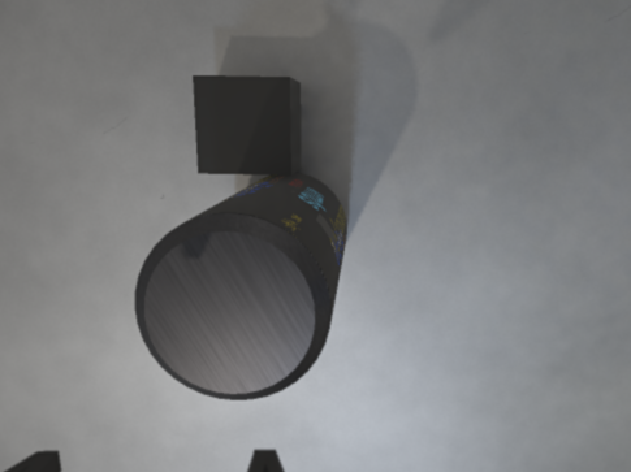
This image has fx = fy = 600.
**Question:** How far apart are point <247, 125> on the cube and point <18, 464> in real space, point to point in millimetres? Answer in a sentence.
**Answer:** A string stretched from point <247, 125> on the cube to point <18, 464> would measure 165 mm.

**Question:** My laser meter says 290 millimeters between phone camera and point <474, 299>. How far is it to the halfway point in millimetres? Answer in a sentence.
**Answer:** Going by the figure you gave, it's 145 mm.

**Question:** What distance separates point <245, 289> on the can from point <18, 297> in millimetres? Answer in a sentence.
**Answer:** Taking depth into account, point <245, 289> on the can and point <18, 297> are 199 mm apart.

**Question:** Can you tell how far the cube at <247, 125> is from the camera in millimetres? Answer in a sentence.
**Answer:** The camera is separated from the cube at <247, 125> by 246 mm.

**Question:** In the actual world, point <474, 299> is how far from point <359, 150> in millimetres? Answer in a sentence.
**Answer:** From point <474, 299> to point <359, 150> it is 92 mm.

